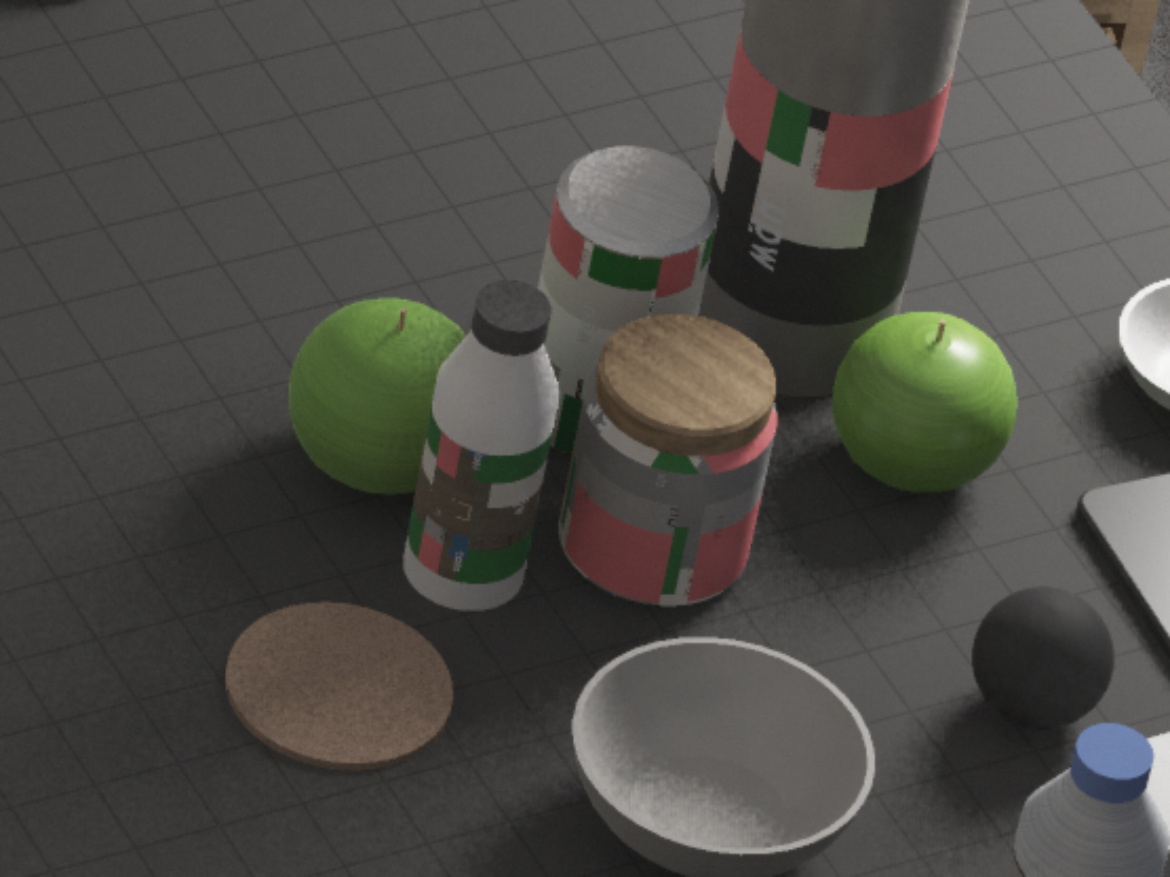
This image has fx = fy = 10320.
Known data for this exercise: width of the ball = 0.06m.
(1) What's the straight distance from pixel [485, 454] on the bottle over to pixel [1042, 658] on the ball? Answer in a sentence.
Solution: I get 0.25m.
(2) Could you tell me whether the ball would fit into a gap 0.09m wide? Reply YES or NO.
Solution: YES.
